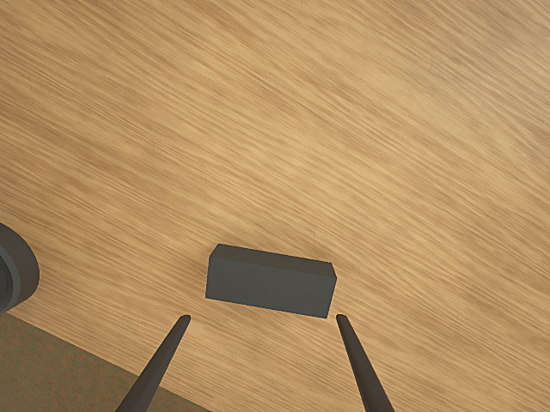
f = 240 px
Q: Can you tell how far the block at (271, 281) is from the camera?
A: about 190mm
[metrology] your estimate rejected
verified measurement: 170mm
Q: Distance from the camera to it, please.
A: 170mm
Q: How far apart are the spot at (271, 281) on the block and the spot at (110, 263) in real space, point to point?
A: about 135mm
